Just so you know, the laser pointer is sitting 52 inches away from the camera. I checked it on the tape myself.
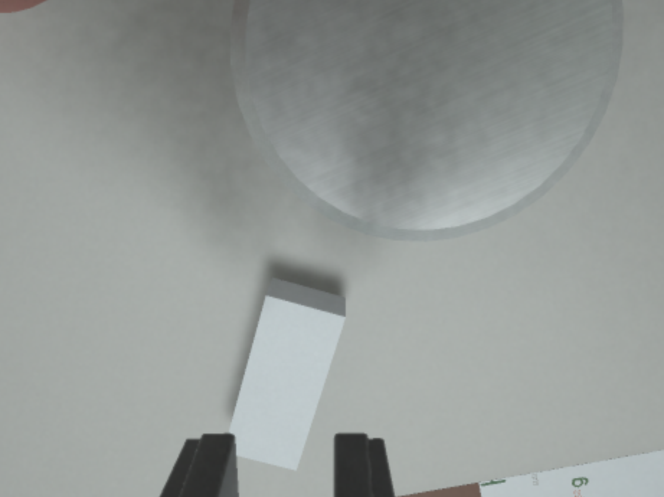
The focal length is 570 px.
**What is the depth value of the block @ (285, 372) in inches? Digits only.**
6.6

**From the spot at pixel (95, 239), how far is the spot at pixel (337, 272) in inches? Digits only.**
2.9

